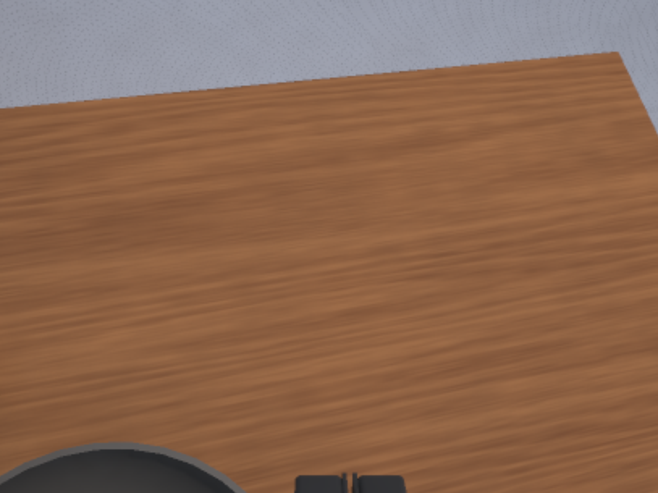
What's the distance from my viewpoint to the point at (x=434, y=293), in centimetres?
43.3
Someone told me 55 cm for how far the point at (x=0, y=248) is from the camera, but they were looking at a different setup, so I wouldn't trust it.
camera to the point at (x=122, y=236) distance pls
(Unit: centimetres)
40.9
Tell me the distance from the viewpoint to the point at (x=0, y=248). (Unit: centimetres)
39.3
